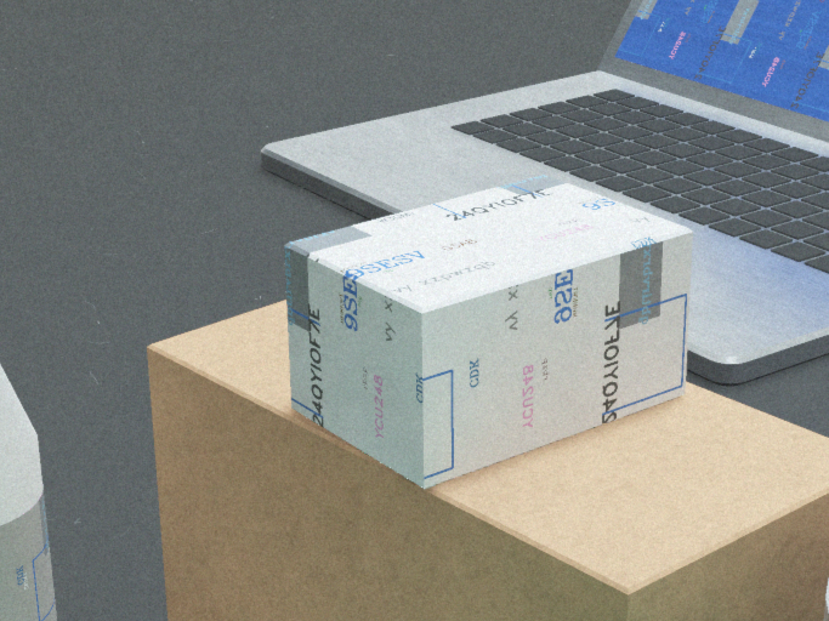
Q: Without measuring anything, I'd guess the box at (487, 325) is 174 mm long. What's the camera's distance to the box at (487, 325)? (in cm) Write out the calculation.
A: Actual size ≈ 9.3 cm
Edges: (290, 383), (690, 277)
Size in pixels = √((690 - 290)² + (383 - 277)²) = 414 px
Focal length ≈ 1900 px
Depth = focal length · actual size / size in pixels = 1900 · 9.3 / 414 = 42.7 cm
